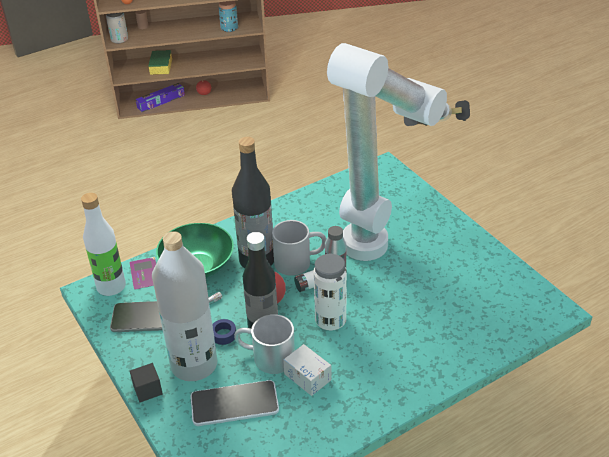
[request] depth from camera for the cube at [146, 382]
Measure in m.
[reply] 1.49m.
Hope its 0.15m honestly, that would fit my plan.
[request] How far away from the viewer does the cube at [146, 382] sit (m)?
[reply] 1.49m.
